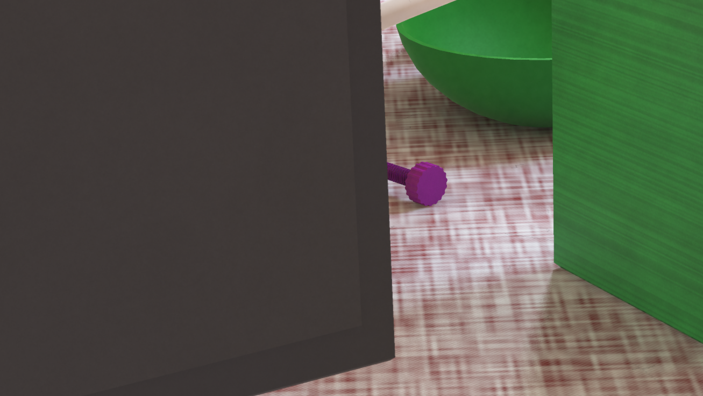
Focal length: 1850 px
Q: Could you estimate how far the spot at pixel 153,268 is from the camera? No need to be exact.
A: Around 42 cm
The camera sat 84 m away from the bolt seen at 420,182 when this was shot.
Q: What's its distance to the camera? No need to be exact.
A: 84 m can't be right. It looks like about 84 cm.
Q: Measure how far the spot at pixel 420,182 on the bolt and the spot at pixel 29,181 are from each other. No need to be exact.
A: Around 45 cm
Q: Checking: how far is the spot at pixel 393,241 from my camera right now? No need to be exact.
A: Around 81 cm
